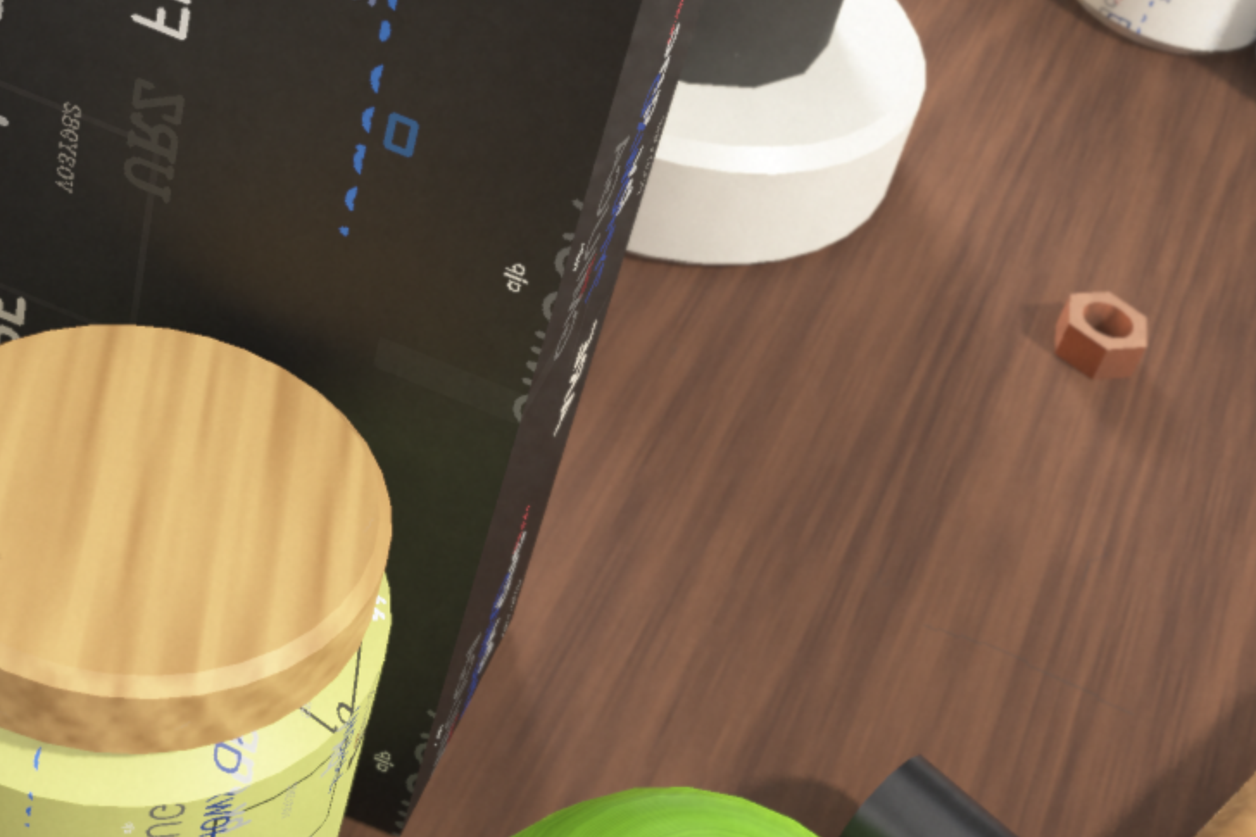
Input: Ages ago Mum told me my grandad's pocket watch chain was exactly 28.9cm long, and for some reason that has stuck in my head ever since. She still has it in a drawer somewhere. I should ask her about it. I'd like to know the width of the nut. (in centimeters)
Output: 2.1cm
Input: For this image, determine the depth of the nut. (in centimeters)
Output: 55cm
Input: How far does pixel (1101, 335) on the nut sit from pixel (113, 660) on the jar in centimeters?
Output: 30.8cm
